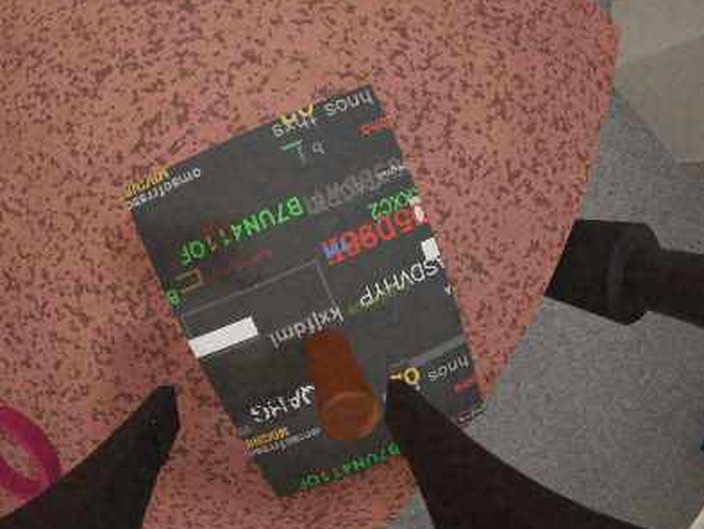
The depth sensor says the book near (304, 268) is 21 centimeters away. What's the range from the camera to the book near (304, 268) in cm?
21

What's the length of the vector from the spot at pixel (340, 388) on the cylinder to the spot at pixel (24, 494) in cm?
32.8

